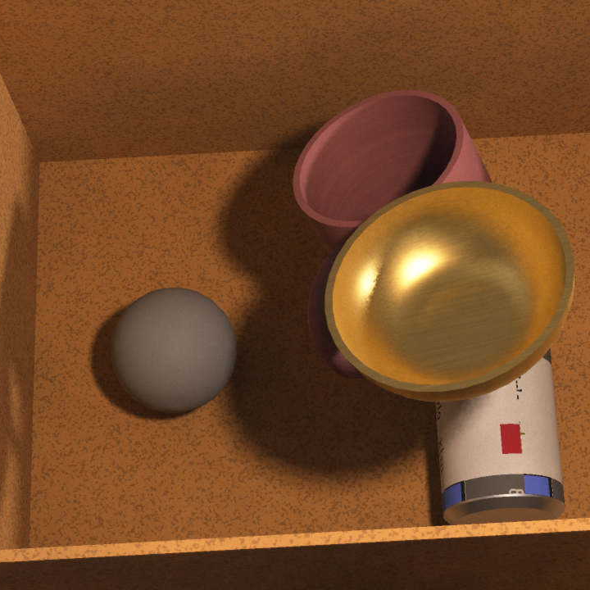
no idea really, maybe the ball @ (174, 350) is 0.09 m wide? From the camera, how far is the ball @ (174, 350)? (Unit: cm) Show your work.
True size ≈ 5.5 cm
Opposite edges: (129, 394), (217, 306)
Size in pixels = sqrt((217 - 129)^2 + (394 - 306)^2) = 124 px
Focal length ≈ 1740 px
Depth = focal length * true size / size in pixels = 1740 * 5.5 / 124 = 77.2 cm
